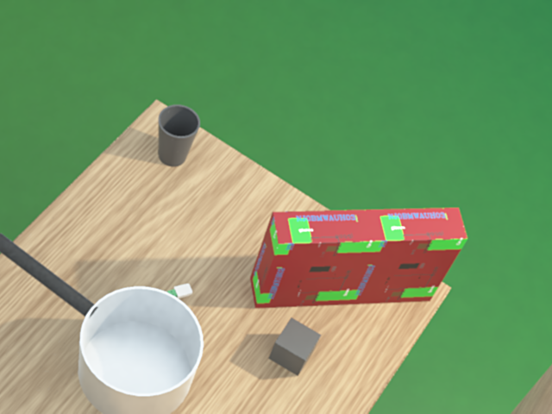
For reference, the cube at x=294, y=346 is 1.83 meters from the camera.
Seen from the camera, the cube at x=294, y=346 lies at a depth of 1.83 meters.
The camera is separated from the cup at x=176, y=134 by 2.05 meters.
